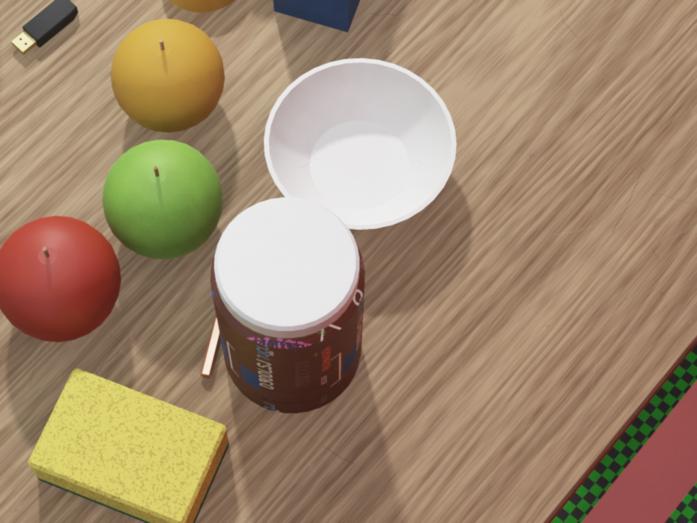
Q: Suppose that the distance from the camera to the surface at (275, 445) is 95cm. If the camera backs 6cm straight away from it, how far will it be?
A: 101cm
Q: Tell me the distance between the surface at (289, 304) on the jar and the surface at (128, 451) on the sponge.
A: 15.3cm
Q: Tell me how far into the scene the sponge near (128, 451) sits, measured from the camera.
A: 91.2cm
